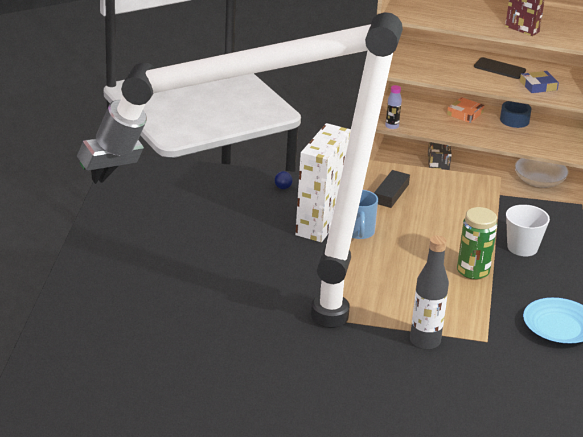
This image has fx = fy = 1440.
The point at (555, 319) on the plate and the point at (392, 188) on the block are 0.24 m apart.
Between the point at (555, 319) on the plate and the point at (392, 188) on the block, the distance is 0.24 m.
